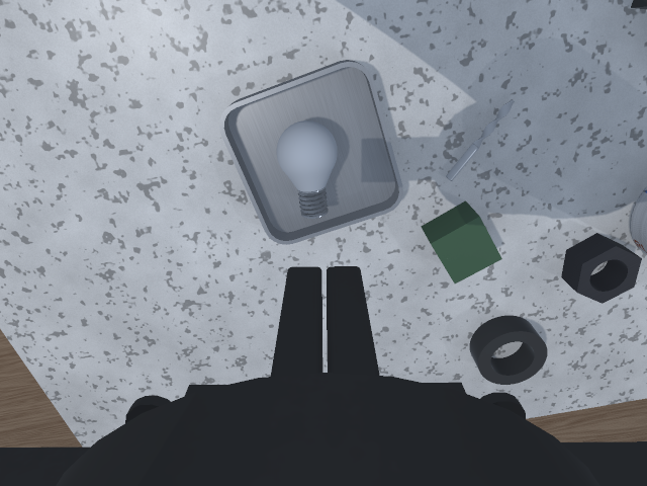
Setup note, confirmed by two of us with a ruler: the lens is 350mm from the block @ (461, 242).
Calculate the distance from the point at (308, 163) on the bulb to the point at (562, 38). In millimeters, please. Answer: 211mm
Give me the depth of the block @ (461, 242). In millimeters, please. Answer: 350mm
